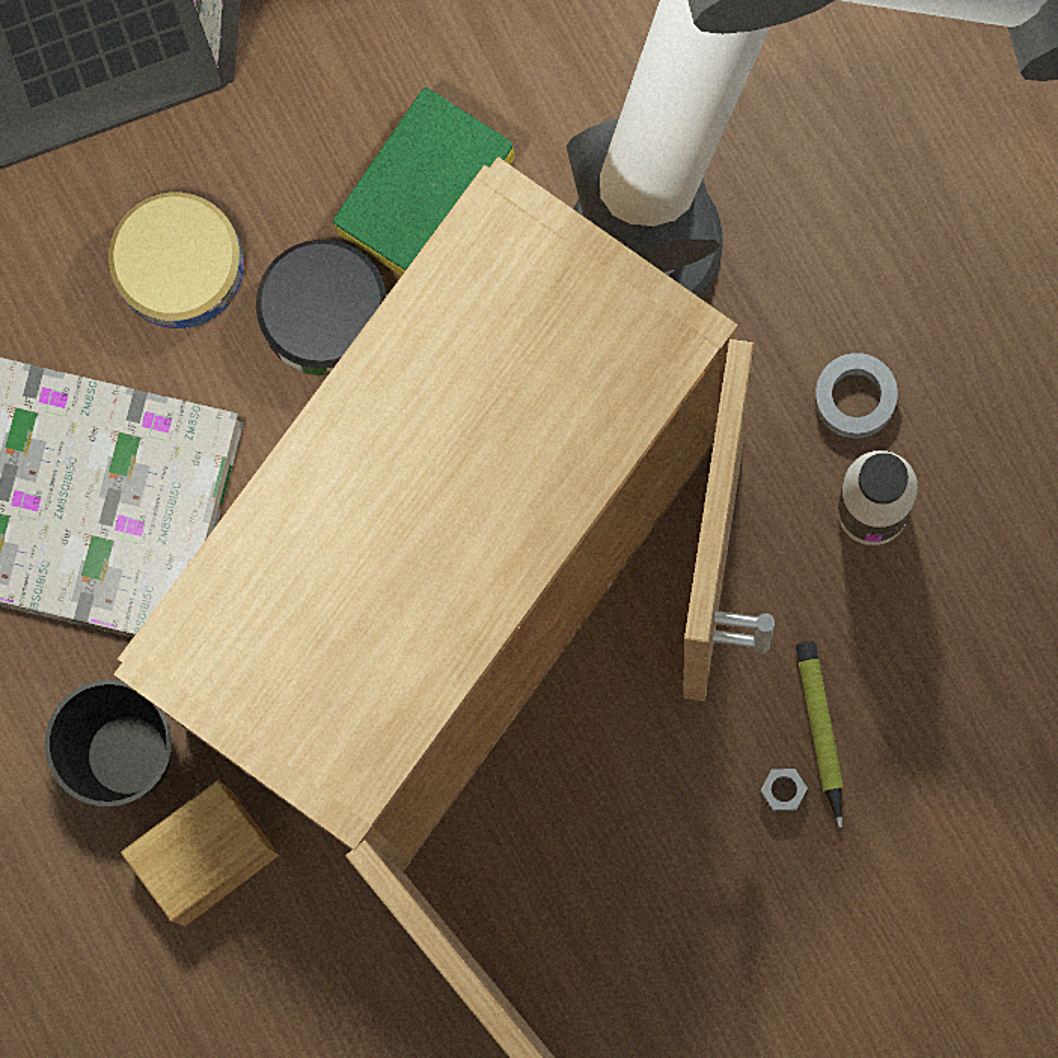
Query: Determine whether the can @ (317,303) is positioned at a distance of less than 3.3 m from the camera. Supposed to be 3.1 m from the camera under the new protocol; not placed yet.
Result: yes
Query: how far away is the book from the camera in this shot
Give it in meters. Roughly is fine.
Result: 2.4 m
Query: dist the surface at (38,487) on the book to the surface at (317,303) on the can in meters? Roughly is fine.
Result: 0.2 m
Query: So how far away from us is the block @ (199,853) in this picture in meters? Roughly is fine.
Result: 2.3 m
